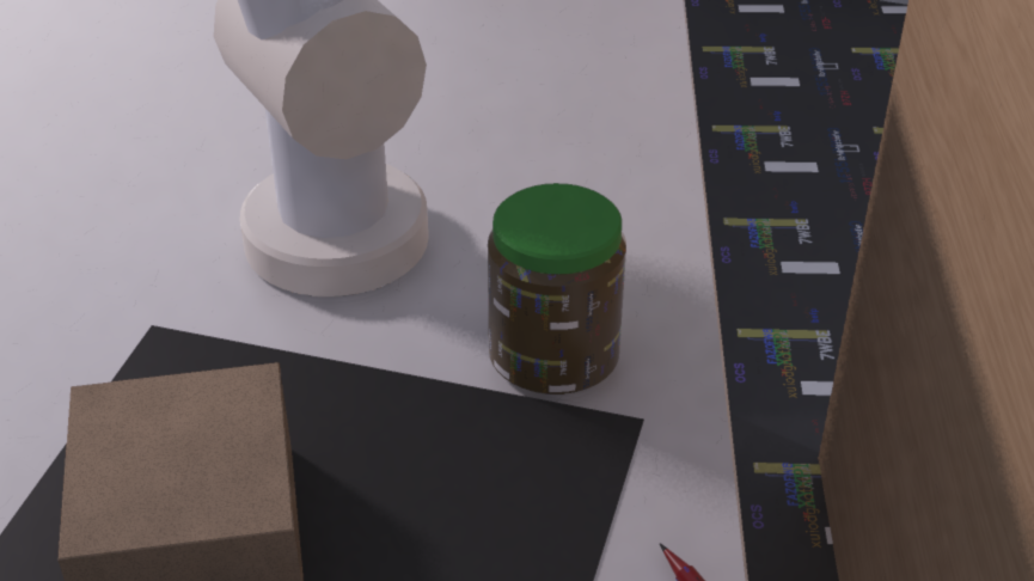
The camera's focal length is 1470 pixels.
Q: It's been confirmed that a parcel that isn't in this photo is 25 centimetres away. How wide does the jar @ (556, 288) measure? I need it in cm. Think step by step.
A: Distance ≈ 94.5 cm
Edges: (488, 288), (623, 288)
Size in the image = 623 - 488 = 135 px
Actual size = distance · size in the image / focal length = 94.5 · 135 / 1470 = 8.7 cm
